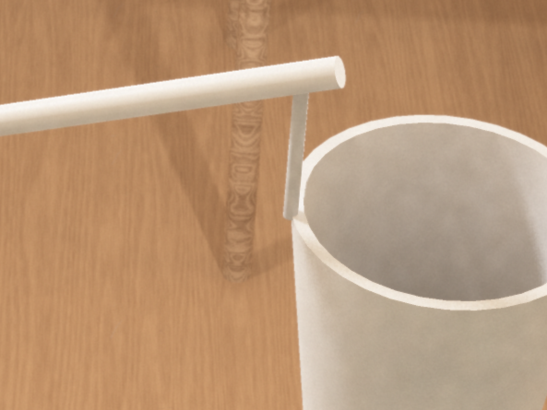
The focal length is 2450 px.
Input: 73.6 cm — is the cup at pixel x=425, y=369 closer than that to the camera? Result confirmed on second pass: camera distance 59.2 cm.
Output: Yes
